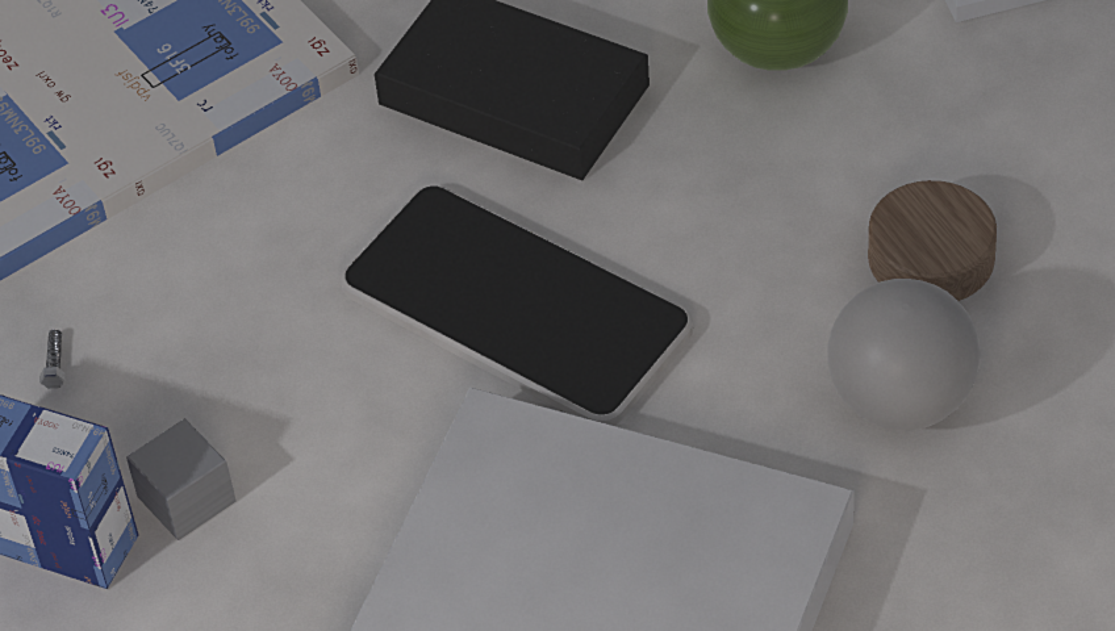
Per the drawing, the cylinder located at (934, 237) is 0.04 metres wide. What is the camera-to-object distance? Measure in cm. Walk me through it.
Physical size = 4.0 cm (as stated)
Opposite edges: (869, 221), (994, 251)
Size in pixels = √((994 - 869)² + (251 - 221)²) = 129 px
Focal length ≈ 3200 px
Depth = focal length · physical size / size in pixels = 3200 · 4.0 / 129 = 99.2 cm
